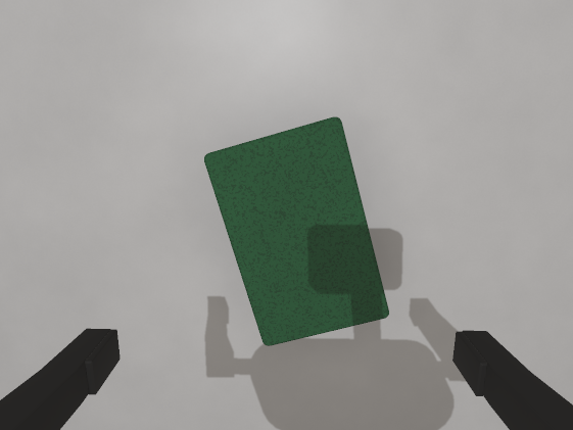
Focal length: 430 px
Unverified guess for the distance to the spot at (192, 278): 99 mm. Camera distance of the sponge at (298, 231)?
225 mm.

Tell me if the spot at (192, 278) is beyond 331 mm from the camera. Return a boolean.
False

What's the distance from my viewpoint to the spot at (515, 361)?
119 mm.

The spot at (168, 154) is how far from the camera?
254 mm.

